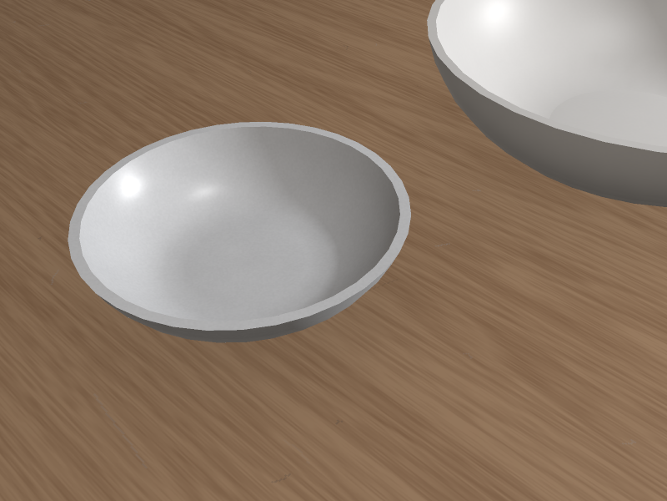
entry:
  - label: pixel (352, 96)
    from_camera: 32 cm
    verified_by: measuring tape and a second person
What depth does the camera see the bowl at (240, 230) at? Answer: 24.9 cm
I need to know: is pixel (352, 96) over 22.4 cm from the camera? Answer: yep
